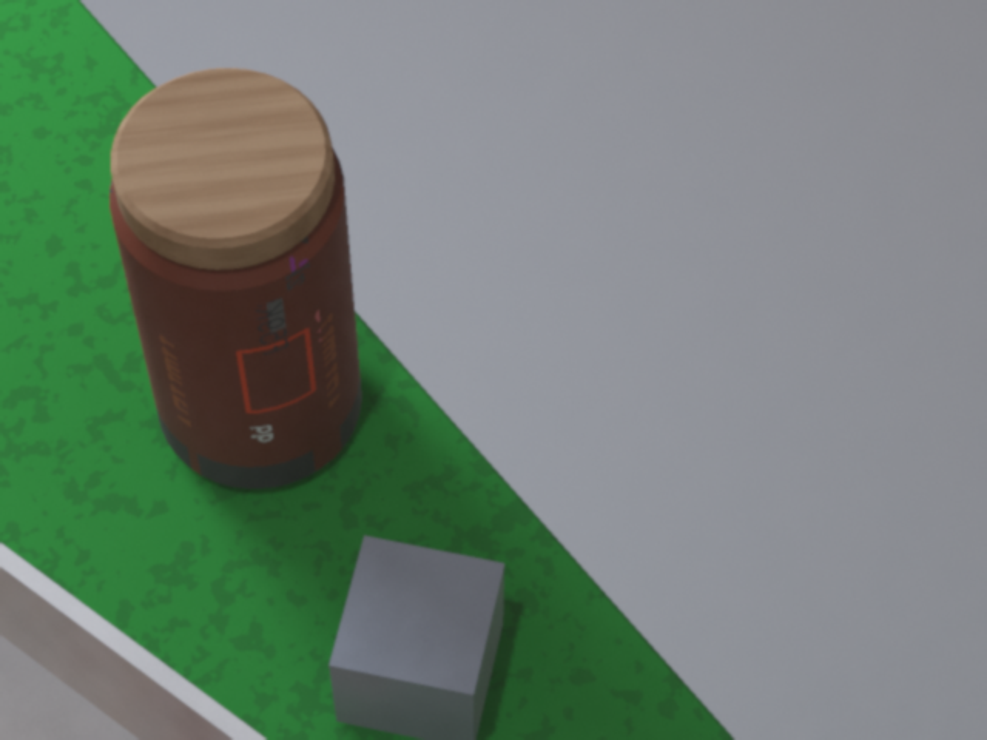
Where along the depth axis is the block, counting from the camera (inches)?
I'd estimate 28.1 inches.
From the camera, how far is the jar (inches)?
About 26.6 inches from the camera.
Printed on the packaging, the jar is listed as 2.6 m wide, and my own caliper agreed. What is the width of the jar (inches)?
2.6 m can't be right. It looks like about 2.6 inches.
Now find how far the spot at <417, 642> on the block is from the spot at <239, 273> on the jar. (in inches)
I'd say 5 inches.
